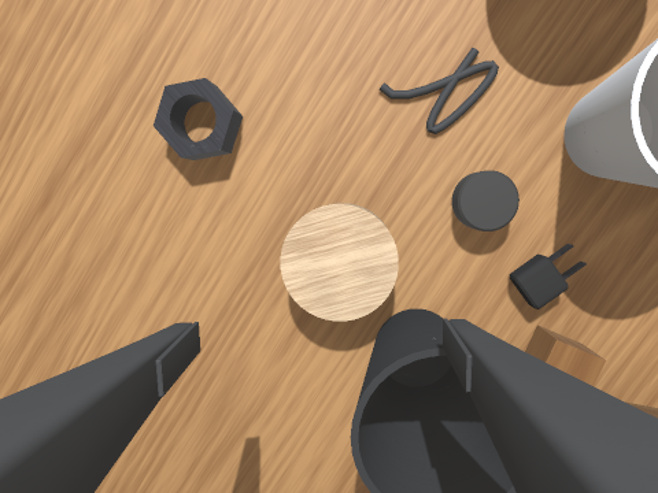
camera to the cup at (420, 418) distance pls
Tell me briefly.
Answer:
Close to 251 mm.
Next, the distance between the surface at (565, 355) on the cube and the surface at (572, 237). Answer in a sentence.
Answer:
I'd say 69 mm.
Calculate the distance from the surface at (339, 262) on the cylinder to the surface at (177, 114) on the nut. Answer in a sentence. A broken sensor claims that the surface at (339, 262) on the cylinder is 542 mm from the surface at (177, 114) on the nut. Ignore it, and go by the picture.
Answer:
My estimate is 122 mm.
